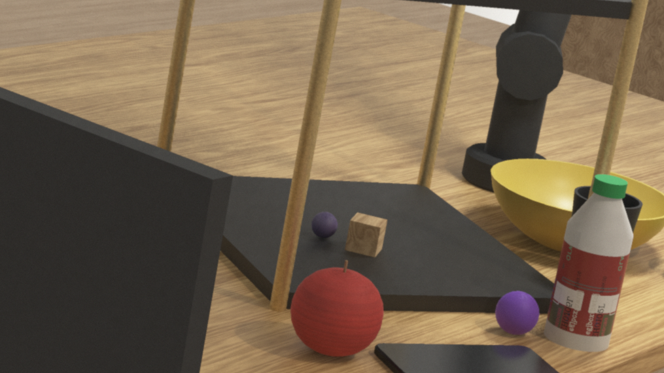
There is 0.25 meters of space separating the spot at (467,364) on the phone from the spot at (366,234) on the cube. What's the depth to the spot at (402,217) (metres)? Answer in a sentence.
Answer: The range from the camera to the spot at (402,217) is 2.18 metres.
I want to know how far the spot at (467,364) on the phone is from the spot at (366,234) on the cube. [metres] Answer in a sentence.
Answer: Going straight from the spot at (467,364) on the phone to the spot at (366,234) on the cube covers 0.25 metres.
